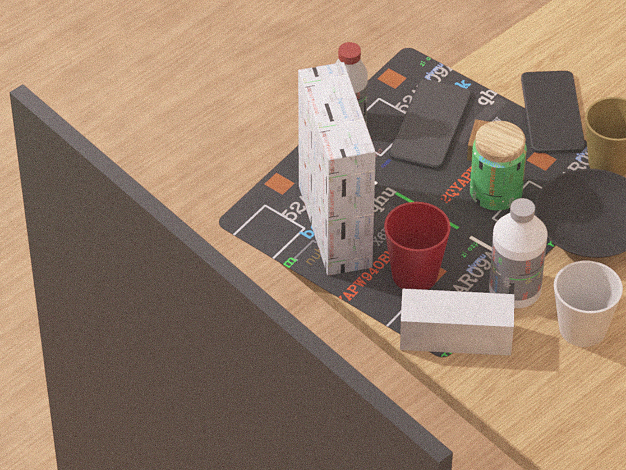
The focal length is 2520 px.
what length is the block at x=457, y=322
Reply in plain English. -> I make the block at x=457, y=322 about 0.5 feet.
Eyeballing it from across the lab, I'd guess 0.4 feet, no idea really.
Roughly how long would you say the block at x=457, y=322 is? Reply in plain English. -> My estimate is 0.5 feet.
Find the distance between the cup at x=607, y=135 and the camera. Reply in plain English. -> Close to 11.1 feet.
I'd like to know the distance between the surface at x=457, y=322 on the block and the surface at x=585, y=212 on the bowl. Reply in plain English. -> ~1 foot
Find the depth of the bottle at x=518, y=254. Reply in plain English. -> Roughly 10.3 feet.
